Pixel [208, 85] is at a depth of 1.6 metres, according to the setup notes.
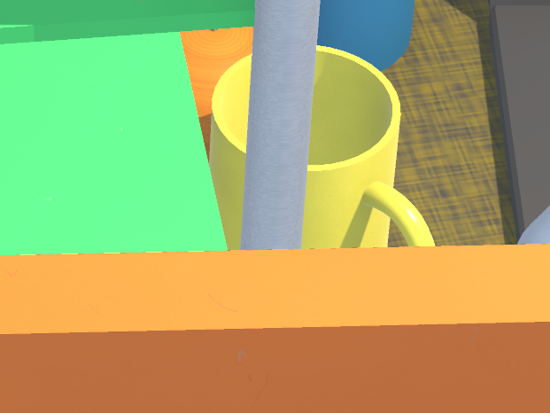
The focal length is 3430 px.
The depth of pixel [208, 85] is 1.6 metres.
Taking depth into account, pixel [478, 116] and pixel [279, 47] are 0.57 metres apart.
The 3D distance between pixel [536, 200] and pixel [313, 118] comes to 0.13 metres.
